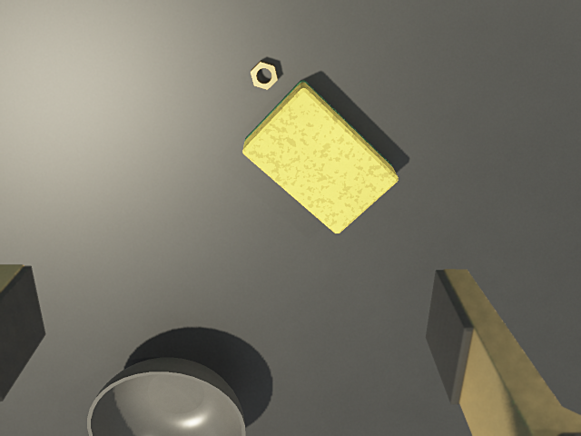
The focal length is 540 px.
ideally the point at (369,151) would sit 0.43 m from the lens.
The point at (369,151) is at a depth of 0.37 m.
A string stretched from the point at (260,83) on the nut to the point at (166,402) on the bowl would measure 0.31 m.
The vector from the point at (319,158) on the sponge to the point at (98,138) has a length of 0.16 m.
